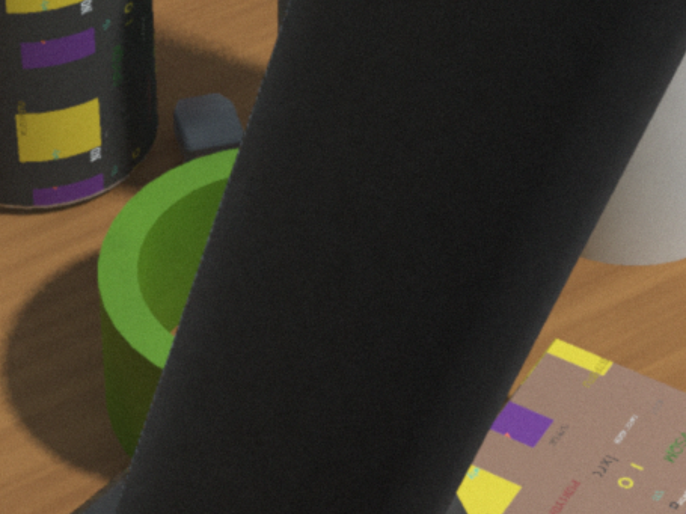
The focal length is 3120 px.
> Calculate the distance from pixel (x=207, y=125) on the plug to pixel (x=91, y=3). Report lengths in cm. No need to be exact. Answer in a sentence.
The direct distance between pixel (x=207, y=125) on the plug and pixel (x=91, y=3) works out to 8 centimetres.
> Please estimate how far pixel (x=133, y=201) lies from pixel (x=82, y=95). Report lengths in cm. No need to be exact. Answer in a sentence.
Measured point to point, pixel (x=133, y=201) and pixel (x=82, y=95) are 5 centimetres apart.
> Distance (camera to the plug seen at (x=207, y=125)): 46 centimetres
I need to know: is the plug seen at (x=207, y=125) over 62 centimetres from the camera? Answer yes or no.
no
